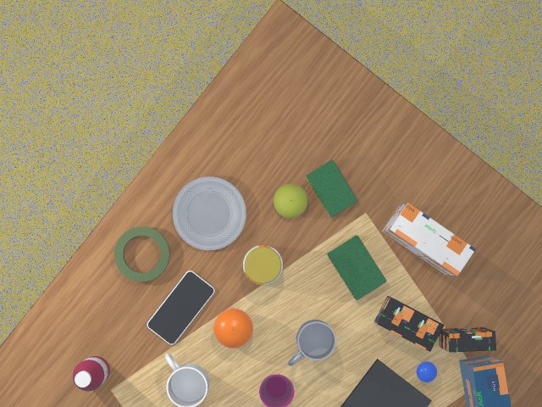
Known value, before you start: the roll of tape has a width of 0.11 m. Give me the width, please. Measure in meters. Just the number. 0.11
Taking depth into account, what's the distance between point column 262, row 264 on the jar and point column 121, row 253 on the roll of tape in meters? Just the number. 0.29
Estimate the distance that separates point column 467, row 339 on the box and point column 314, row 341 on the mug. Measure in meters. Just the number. 0.33
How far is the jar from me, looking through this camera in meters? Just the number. 3.09
